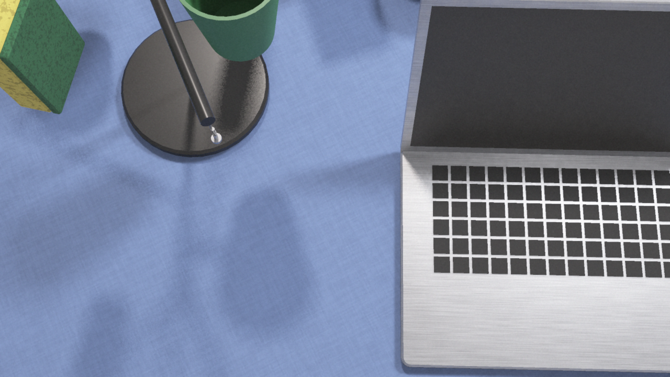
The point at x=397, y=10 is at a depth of 81 centimetres.
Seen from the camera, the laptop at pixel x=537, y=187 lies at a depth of 74 centimetres.
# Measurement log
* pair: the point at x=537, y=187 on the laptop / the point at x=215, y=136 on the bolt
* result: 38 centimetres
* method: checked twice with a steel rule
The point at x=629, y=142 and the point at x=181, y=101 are 46 centimetres apart.
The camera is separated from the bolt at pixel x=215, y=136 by 48 centimetres.
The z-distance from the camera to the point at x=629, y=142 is 73 centimetres.
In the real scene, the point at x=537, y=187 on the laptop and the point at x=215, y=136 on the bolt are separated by 38 centimetres, point to point.
